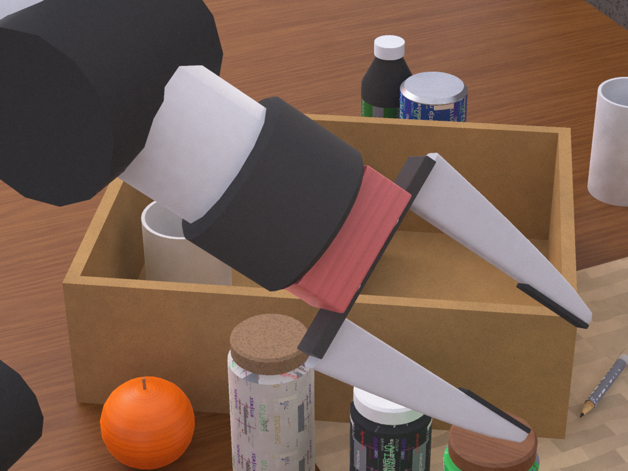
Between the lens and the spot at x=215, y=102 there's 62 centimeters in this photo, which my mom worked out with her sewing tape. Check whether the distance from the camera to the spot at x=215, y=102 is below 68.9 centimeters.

yes

